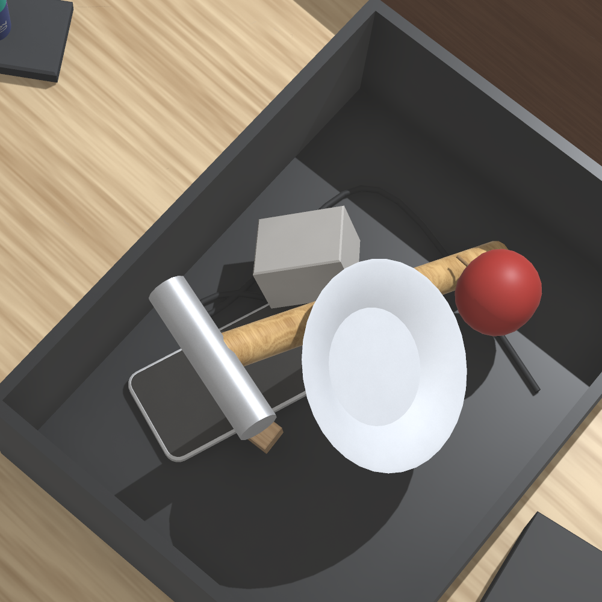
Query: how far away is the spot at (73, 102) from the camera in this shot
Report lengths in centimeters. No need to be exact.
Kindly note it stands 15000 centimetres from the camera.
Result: 15000 centimetres can't be right. It looks like about 131 centimetres.
